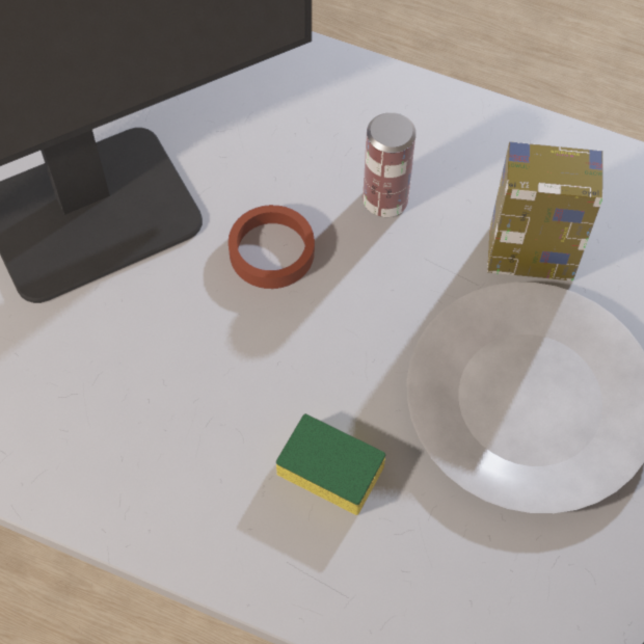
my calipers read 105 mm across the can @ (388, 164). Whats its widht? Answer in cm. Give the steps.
Physical size = 10.5 cm (as stated)
So the width is 10.5 cm.
